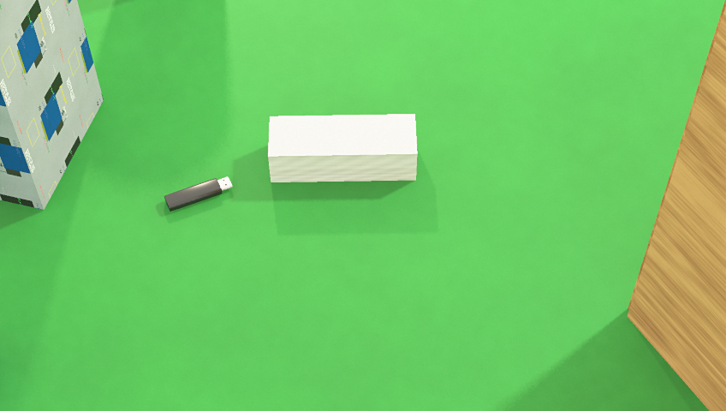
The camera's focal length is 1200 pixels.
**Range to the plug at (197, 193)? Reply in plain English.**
Looks like 0.707 m.

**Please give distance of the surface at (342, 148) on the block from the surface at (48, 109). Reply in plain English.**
It's about 0.171 m.

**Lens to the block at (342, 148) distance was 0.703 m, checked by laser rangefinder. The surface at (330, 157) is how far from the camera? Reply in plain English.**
The depth is 0.702 m.

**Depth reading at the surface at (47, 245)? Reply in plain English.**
The camera is 0.692 m from the surface at (47, 245).

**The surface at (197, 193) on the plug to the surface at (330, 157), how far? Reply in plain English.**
Straight line: 0.081 m.

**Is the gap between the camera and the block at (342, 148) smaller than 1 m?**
Yes.

